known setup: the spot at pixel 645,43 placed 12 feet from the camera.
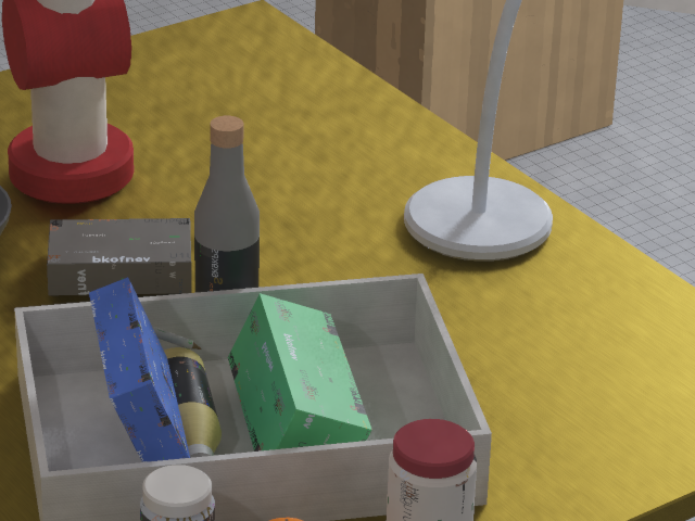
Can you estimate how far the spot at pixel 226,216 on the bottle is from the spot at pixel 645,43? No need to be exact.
7 feet
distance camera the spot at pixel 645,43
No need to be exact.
12 feet
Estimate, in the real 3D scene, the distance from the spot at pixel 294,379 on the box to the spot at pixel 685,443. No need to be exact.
1 foot
